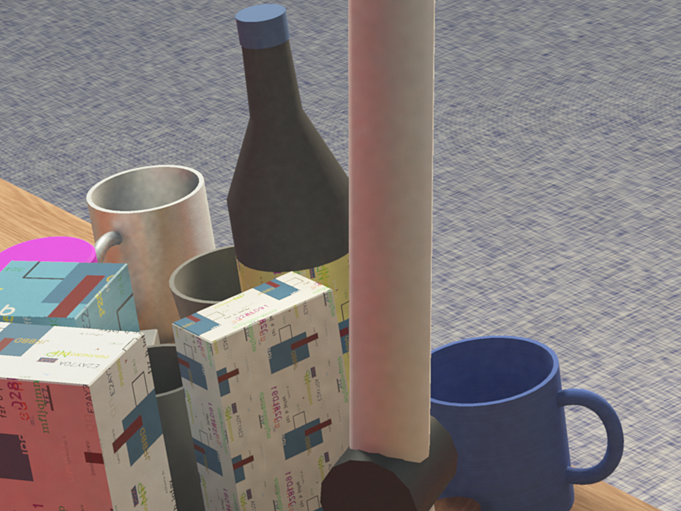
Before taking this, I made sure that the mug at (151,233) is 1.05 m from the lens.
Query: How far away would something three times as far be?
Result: It works out to 3.15 m.
